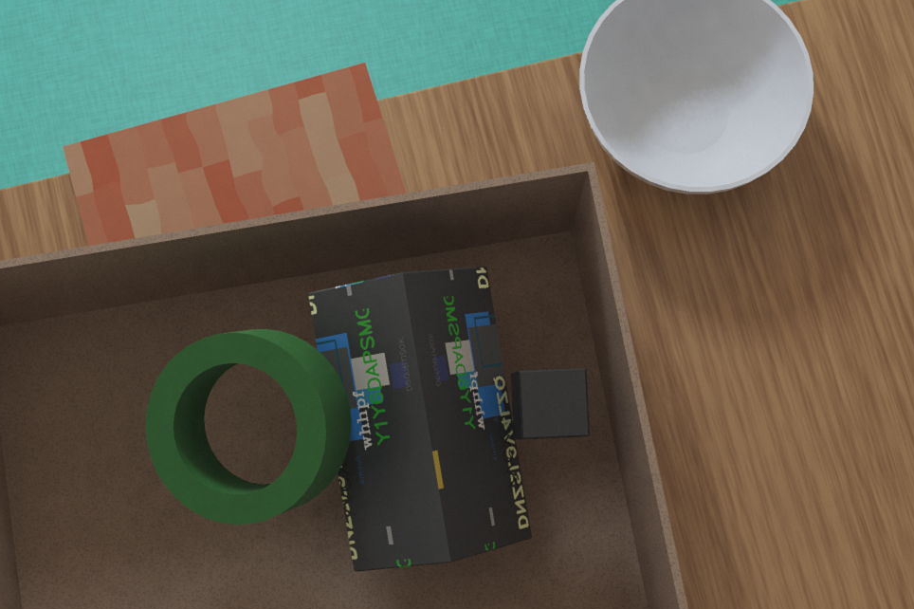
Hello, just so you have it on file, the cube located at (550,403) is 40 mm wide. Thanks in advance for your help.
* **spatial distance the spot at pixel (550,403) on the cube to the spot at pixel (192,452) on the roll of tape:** 192 mm.
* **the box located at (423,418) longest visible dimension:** 152 mm.
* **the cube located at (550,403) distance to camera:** 981 mm.
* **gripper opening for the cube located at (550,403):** 40 mm.
